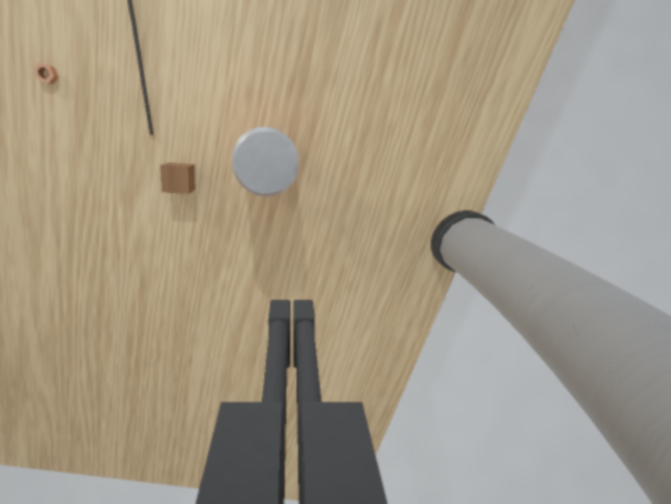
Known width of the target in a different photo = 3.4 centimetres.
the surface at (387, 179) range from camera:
46.3 centimetres.
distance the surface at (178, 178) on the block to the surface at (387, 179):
27.5 centimetres.
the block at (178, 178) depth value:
38.2 centimetres.
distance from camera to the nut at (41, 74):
34.1 centimetres.
